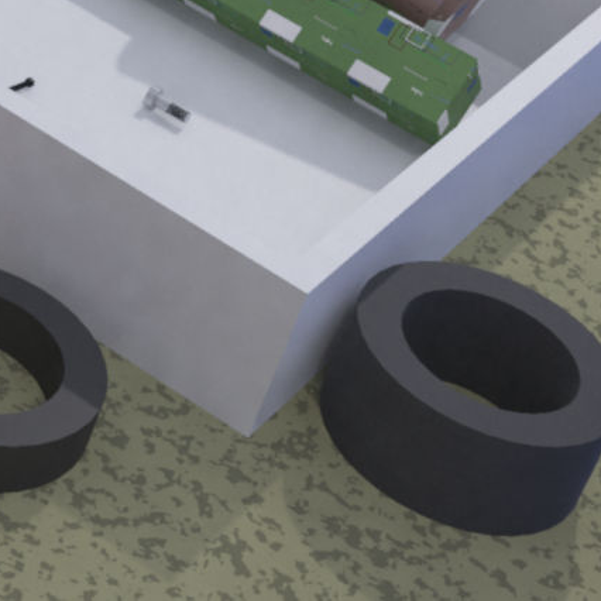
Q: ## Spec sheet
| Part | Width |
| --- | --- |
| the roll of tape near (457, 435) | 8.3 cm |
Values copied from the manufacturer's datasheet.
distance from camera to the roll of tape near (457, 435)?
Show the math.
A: Actual size: about 8.3 cm (given)
Edges: (343, 335), (597, 462)
Size in pixels = sqrt((597 - 343)^2 + (462 - 335)^2) = 284 px
Focal length: about 2580 px
Depth = focal length * actual size / size in pixels = 2580 * 8.3 / 284 = 75.4 cm
